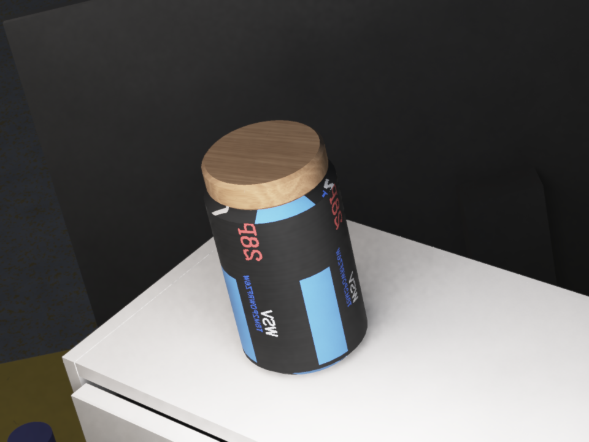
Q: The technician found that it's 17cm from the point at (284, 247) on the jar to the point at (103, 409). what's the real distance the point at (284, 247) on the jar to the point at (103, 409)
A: 17cm
